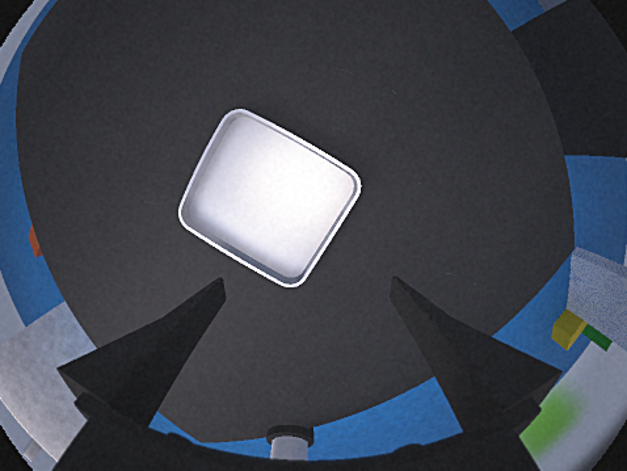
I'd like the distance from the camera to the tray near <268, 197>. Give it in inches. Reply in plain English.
About 8.4 in.
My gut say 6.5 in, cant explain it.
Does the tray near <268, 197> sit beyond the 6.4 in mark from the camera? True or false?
True
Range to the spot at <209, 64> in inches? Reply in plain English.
The spot at <209, 64> sits about 7.1 in away.
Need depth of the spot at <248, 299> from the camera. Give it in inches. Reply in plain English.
Around 9.5 in.
